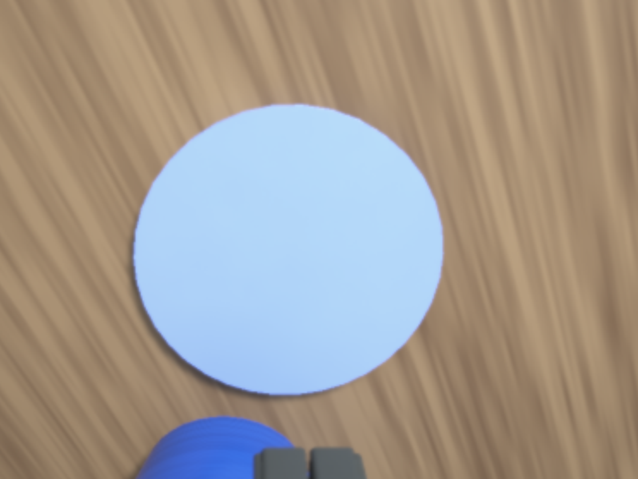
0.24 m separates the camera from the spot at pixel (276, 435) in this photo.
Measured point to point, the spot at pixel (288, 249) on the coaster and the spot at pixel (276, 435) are 0.093 m apart.
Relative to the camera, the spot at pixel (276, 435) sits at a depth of 0.24 m.
